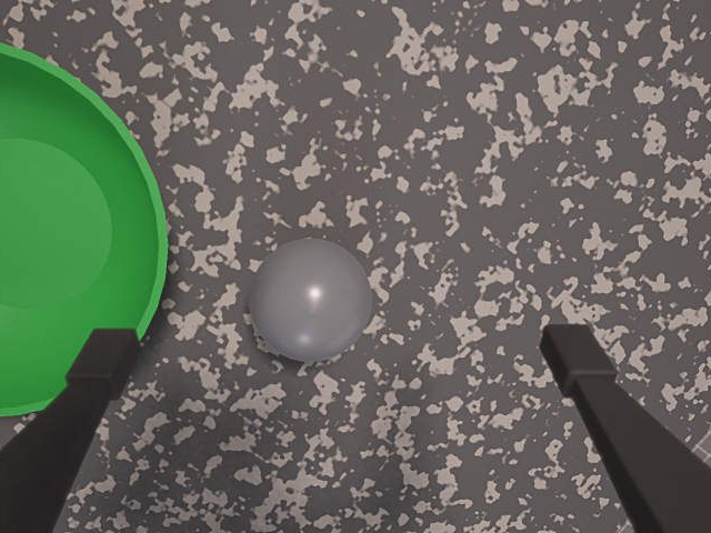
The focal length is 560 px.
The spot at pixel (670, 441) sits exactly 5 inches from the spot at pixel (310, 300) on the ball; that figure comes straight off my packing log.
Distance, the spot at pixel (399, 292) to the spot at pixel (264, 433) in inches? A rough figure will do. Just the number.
4
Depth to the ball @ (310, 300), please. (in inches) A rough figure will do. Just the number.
8
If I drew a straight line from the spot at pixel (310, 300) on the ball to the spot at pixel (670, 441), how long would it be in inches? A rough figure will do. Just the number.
5
